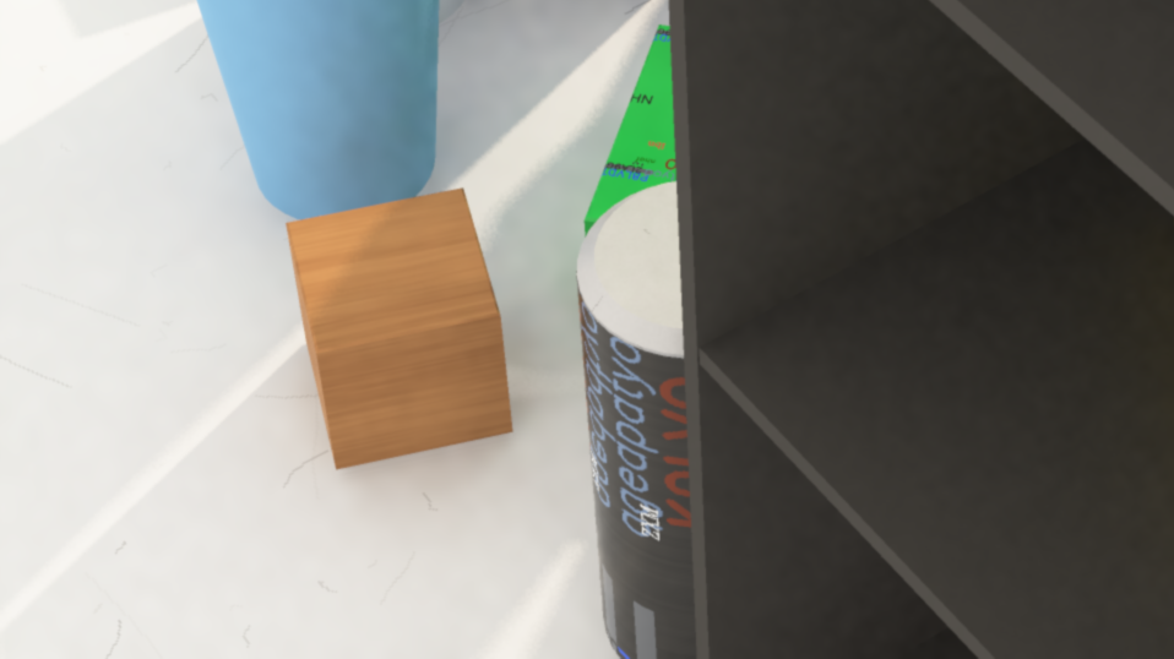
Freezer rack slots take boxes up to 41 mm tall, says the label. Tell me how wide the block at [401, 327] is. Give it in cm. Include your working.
Depth: about 79.9 cm
Edge pixels: (308, 346), (497, 306)
Span in pixels = sqrt((497 - 308)^2 + (346 - 306)^2) = 193 px
Focal length: about 3180 px
True span = depth * span in pixels / focal length = 79.9 * 193 / 3180 = 4.8 cm
